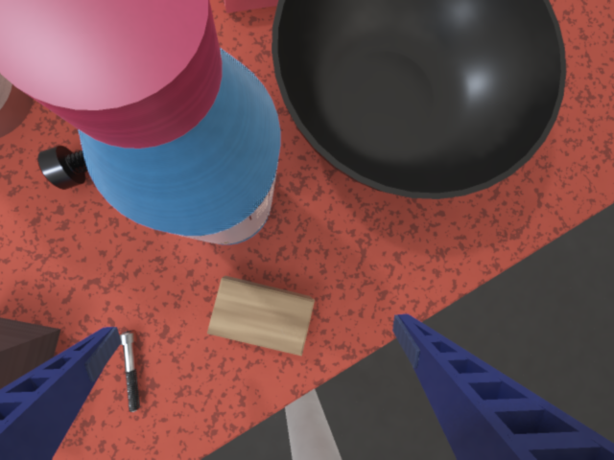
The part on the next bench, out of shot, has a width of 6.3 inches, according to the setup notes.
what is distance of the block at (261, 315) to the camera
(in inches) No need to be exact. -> 6 inches
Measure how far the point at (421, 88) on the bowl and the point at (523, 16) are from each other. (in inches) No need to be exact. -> 2 inches
